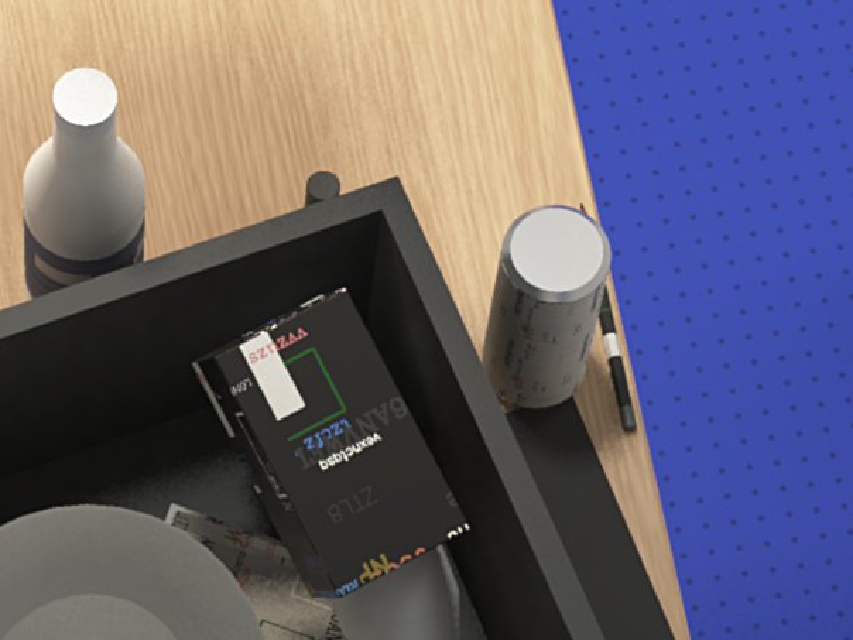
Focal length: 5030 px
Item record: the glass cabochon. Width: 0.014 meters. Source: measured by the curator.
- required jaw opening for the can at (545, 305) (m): 0.05
